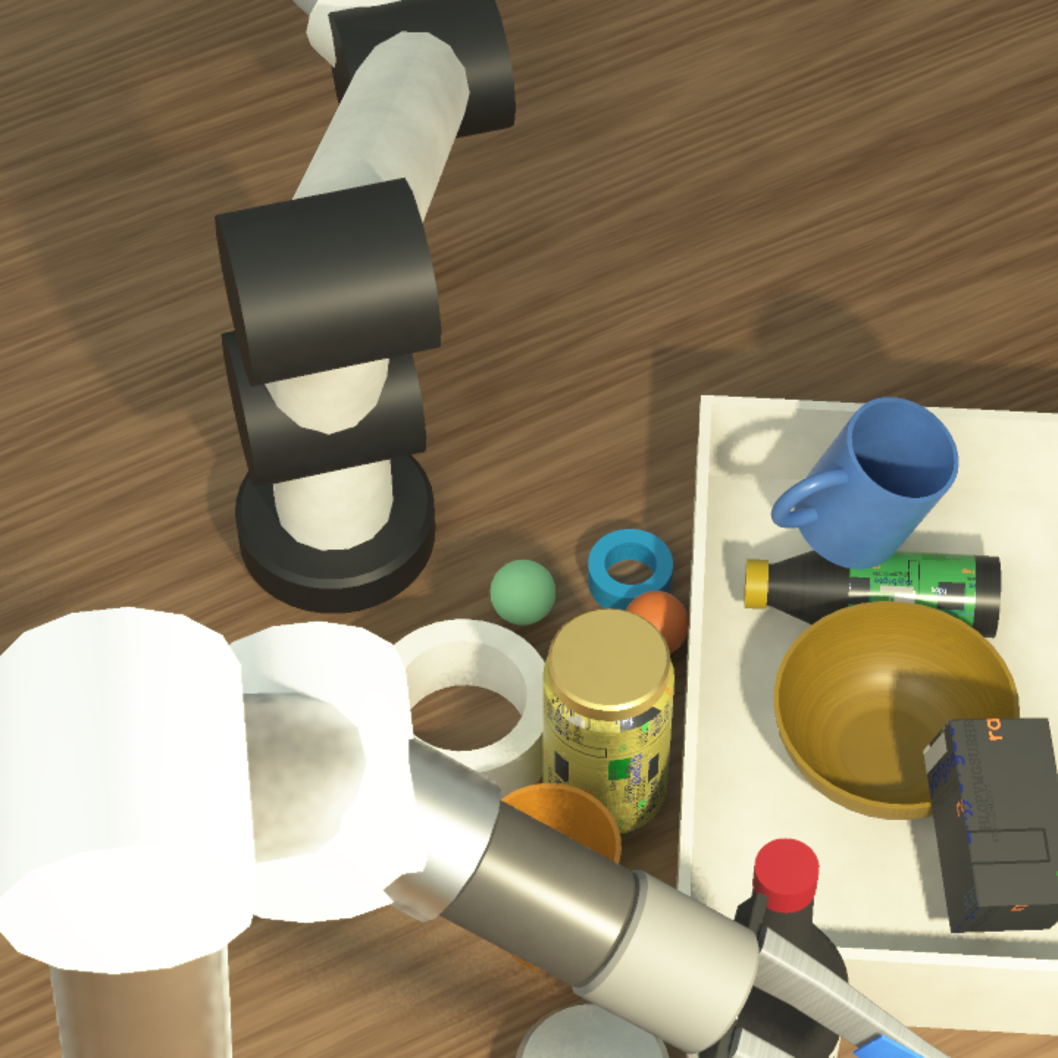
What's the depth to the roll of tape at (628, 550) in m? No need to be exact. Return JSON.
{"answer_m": 1.8}
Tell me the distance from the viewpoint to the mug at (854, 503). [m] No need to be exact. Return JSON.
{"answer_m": 1.7}
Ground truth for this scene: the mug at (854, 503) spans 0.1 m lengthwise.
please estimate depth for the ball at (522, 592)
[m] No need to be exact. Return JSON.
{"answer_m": 1.7}
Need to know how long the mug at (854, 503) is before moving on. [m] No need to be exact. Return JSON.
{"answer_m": 0.1}
